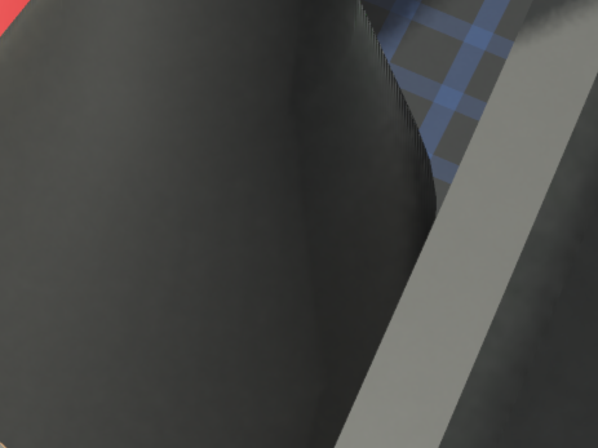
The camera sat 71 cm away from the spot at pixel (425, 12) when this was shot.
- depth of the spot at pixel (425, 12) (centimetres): 71
